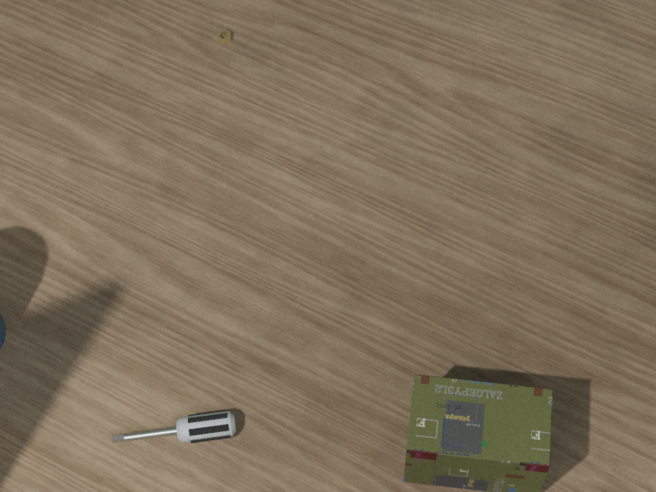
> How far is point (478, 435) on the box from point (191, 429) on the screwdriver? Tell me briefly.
approx 235 millimetres
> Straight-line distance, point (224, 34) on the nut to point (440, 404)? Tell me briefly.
That's roughly 470 millimetres.
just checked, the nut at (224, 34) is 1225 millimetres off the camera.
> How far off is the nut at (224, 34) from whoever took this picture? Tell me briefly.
That's given as 1225 millimetres.
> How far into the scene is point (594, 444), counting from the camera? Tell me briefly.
1014 millimetres.
